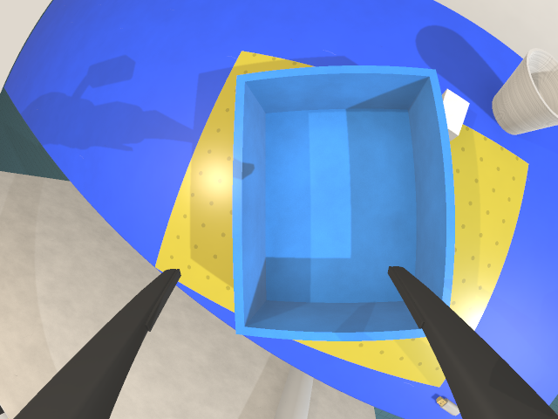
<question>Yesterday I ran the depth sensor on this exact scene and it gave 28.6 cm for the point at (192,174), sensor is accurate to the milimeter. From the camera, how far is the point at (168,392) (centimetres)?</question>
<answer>43.1 cm.</answer>
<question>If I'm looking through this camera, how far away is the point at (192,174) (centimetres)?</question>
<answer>28.6 cm.</answer>
